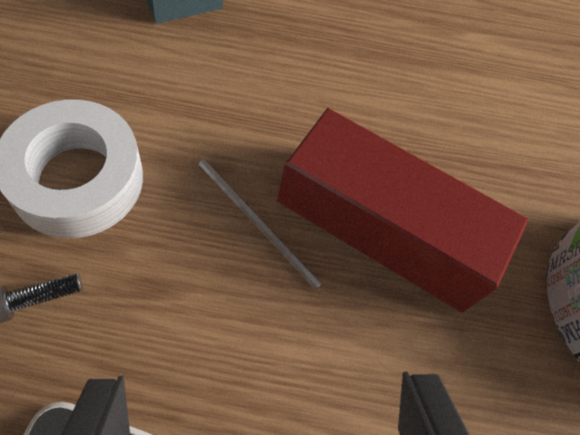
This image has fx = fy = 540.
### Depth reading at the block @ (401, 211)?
204 mm

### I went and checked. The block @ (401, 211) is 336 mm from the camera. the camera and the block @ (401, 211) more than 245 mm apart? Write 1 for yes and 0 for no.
1

